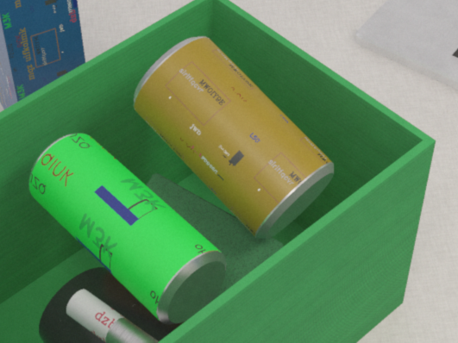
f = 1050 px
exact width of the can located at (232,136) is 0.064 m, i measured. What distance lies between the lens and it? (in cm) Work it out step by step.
True span ≈ 6.4 cm (your figure)
Edge pixels: (193, 172), (267, 98)
Span in pixels = sqrt((267 - 193)^2 + (172 - 98)^2) = 105 px
Depth = focal length * true span / span in pixels = 1050 * 6.4 / 105 = 64.0 cm
